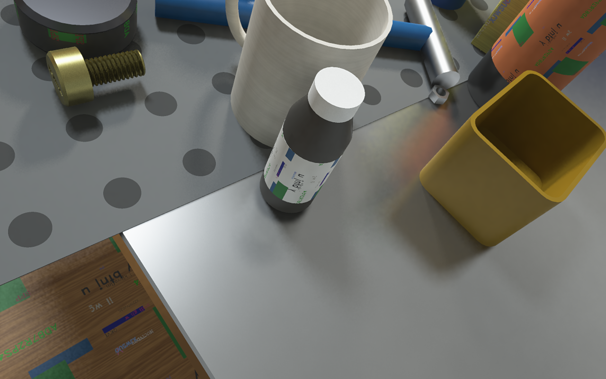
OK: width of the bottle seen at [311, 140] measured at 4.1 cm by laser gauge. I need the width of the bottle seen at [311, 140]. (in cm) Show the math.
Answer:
Actual size: about 4.1 cm, as given
Answer: 4.1 cm
